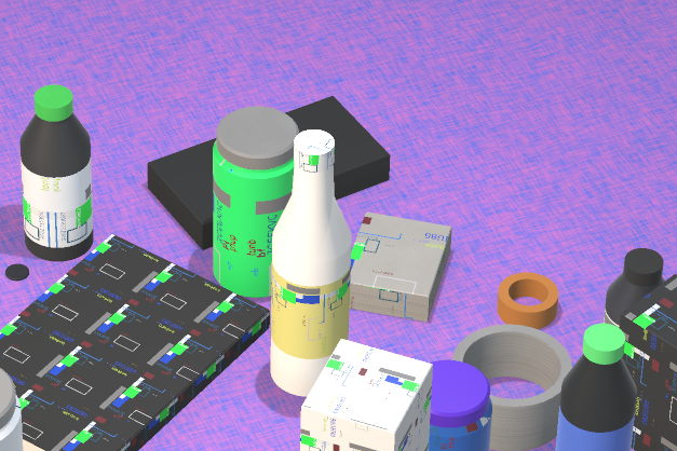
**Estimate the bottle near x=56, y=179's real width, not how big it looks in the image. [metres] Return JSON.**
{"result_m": 0.05}

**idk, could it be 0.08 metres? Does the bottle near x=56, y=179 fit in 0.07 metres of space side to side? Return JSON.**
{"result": true}

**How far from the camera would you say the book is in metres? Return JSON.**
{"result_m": 2.67}

